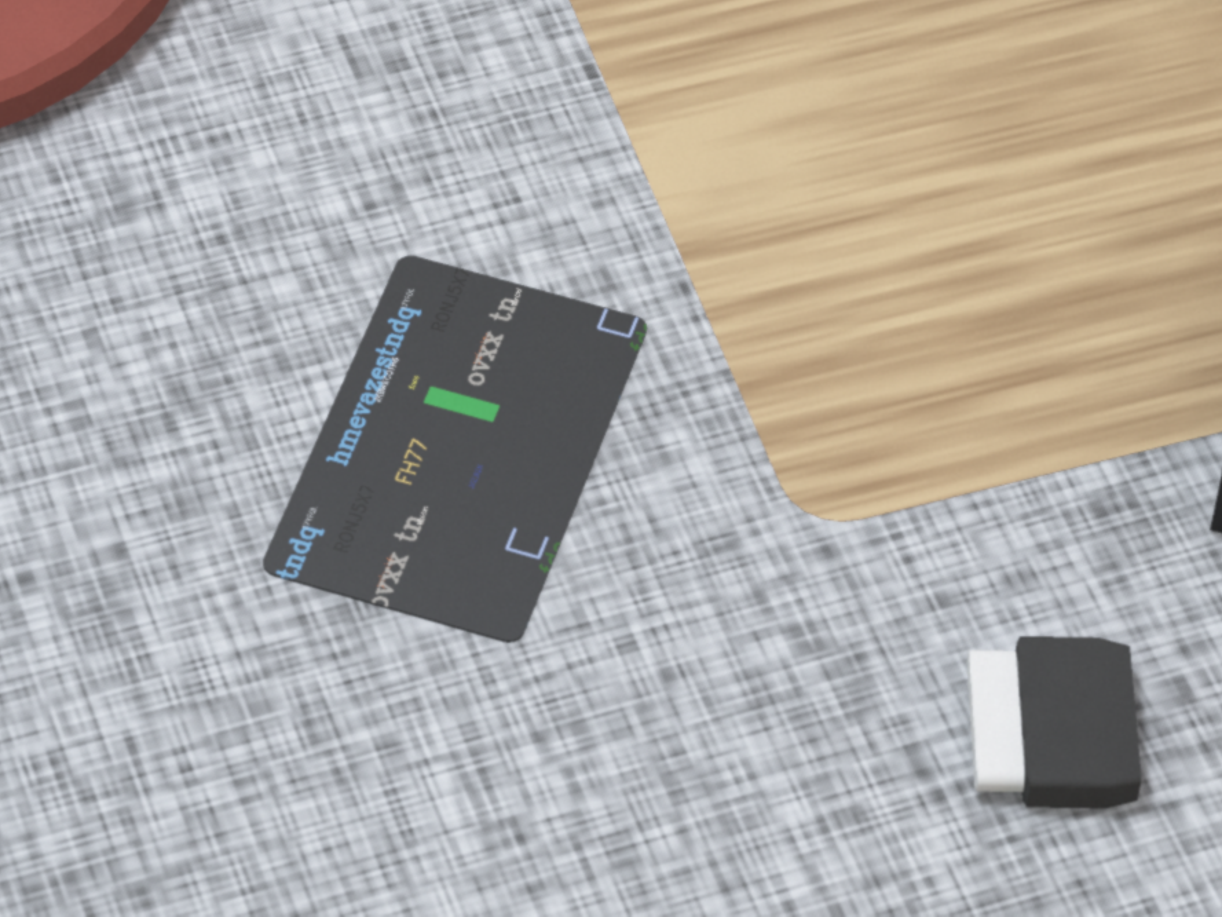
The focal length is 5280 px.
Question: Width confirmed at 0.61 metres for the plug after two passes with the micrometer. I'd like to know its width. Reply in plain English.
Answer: Roughly 0.031 metres. The 0.61 metres figure must have the wrong number or unit.

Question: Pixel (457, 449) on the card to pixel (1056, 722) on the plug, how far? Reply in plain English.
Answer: About 0.134 metres, straight-line.

